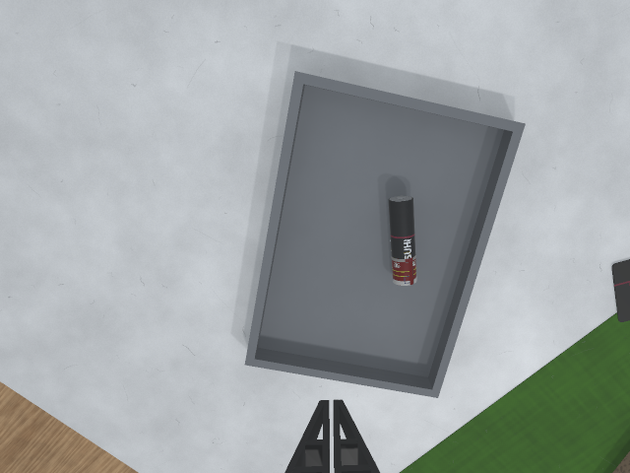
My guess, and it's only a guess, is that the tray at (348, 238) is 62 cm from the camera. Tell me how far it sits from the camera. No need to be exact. About 34 cm
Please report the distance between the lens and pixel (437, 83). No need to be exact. About 31 cm
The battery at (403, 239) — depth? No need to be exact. About 32 cm
